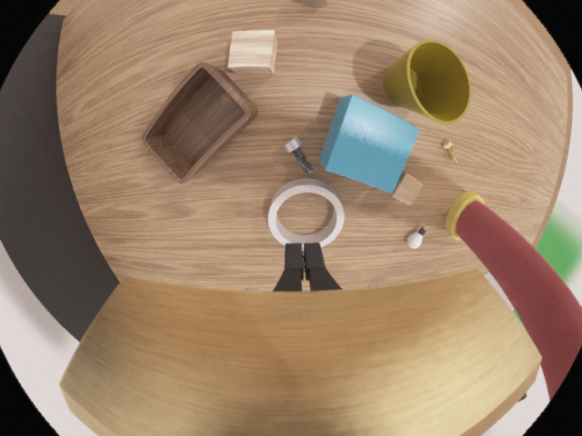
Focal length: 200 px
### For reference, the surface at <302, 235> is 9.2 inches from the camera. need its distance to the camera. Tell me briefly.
9.2 inches, going by the figure you gave.

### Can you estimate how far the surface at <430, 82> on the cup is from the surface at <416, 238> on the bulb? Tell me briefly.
Straight line: 7.3 inches.

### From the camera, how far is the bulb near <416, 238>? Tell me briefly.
8.6 inches from the camera.

